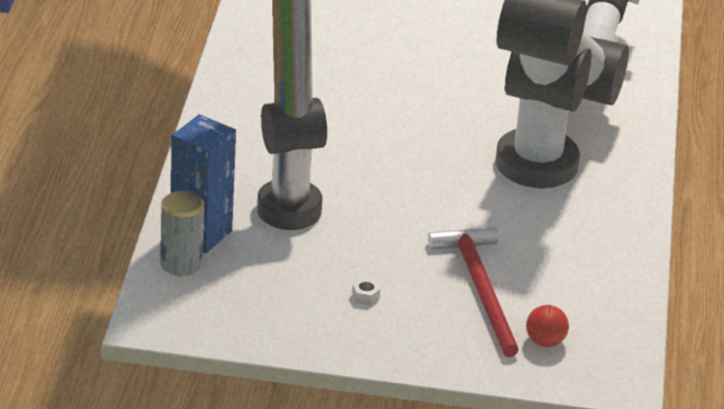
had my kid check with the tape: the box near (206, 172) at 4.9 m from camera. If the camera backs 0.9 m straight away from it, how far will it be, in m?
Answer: 5.8
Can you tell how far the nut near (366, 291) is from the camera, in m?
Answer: 4.9
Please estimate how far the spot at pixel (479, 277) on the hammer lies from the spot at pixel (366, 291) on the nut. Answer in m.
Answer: 0.2
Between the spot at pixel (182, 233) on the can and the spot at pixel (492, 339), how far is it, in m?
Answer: 0.6
